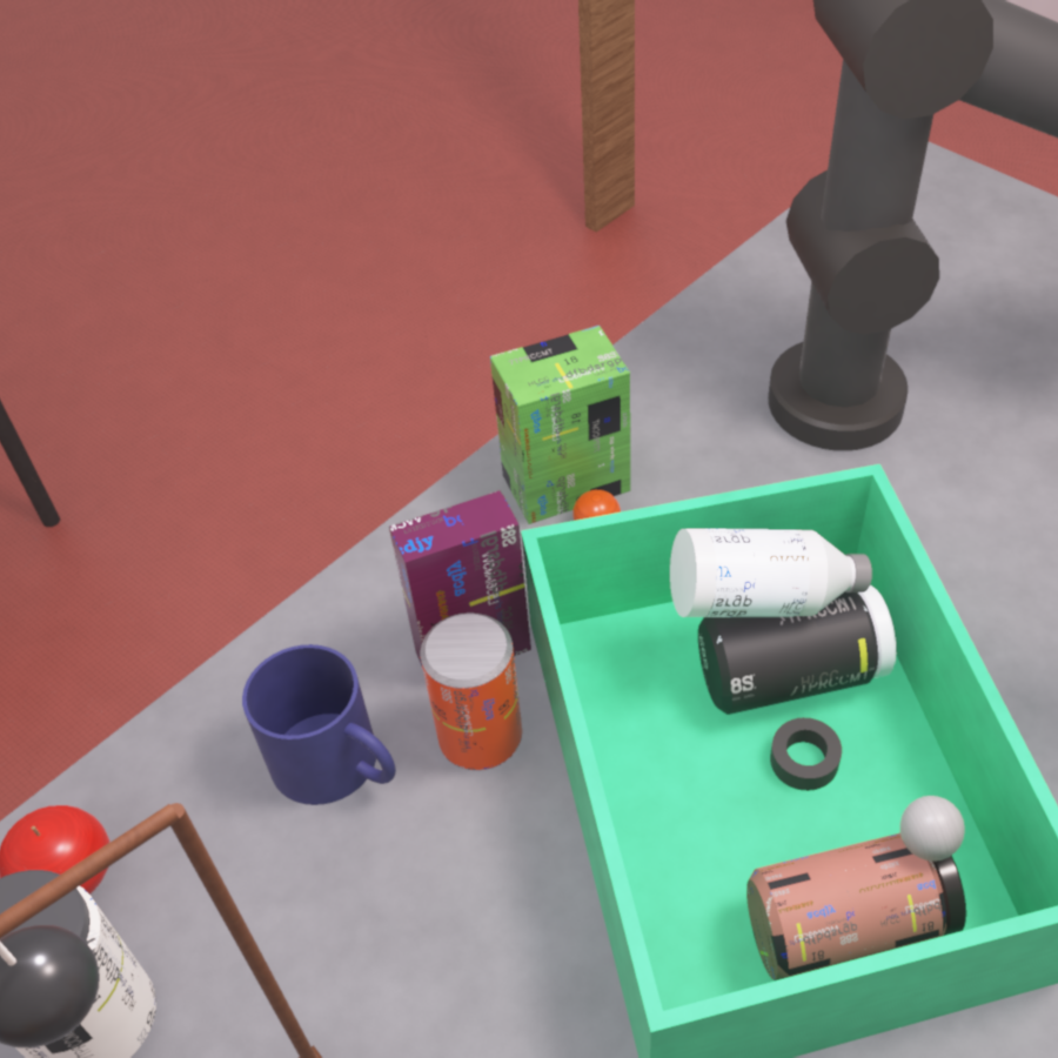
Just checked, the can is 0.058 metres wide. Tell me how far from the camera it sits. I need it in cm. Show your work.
Physical span = 5.8 cm (given)
Edges: (429, 697), (516, 686)
Apparent span = √((516 - 429)² + (697 - 686)²) = 88 px
Focal length ≈ 1290 px
Depth = focal length × physical span / apparent span = 1290 × 5.8 / 88 = 85.0 cm
